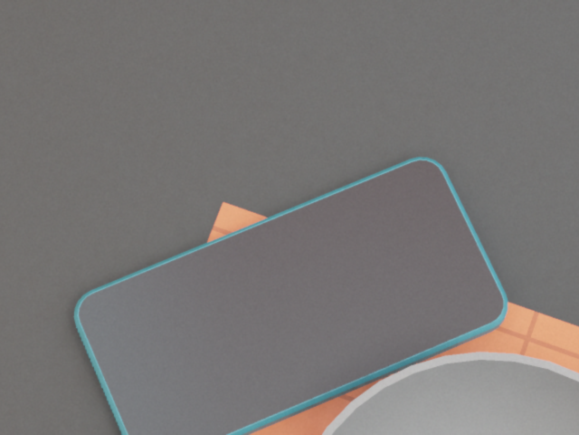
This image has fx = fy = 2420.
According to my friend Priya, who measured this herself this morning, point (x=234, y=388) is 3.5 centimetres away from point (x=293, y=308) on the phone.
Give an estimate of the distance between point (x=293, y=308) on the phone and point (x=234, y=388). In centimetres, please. 3.5
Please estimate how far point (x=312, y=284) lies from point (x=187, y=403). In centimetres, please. 6.1
